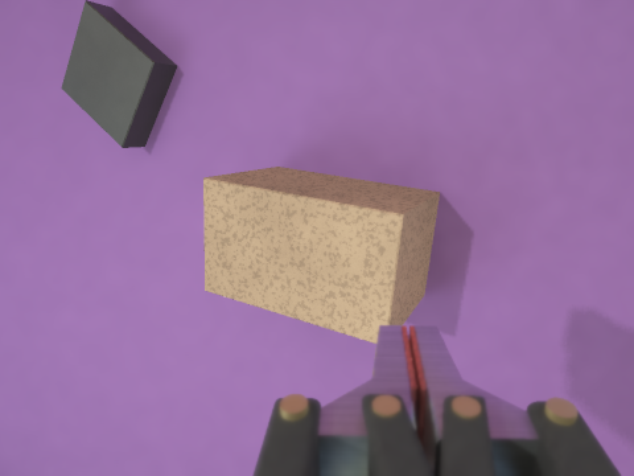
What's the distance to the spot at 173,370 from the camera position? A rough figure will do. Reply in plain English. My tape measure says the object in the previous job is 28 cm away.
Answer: In camera coordinates, the spot at 173,370 has a depth of 41 cm.
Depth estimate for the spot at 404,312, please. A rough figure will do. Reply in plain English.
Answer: The z-distance from the camera to the spot at 404,312 is 23 cm.
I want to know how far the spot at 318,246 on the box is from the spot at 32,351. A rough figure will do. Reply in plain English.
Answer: The 3D distance between the spot at 318,246 on the box and the spot at 32,351 comes to 48 cm.
